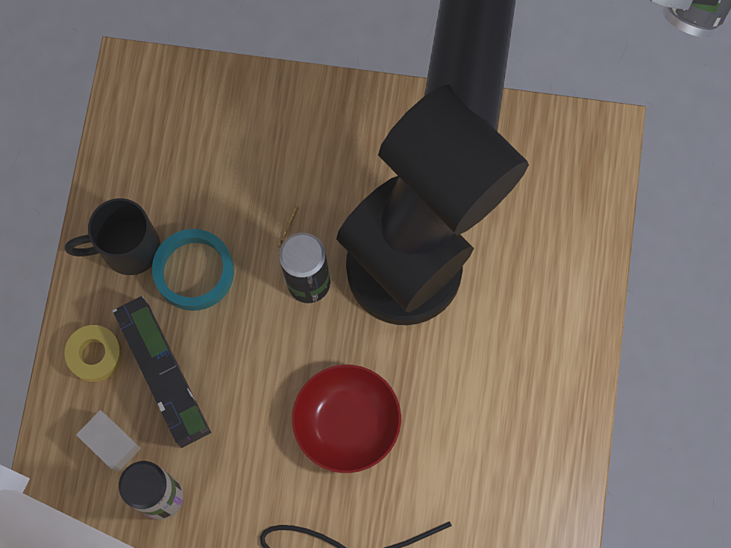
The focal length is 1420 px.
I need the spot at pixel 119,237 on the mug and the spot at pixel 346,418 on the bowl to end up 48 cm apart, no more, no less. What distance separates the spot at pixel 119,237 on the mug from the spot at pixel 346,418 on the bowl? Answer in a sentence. The spot at pixel 119,237 on the mug and the spot at pixel 346,418 on the bowl are 36 cm apart.
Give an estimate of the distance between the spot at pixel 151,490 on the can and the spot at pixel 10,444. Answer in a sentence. The straight-line distance between the spot at pixel 151,490 on the can and the spot at pixel 10,444 is 119 cm.
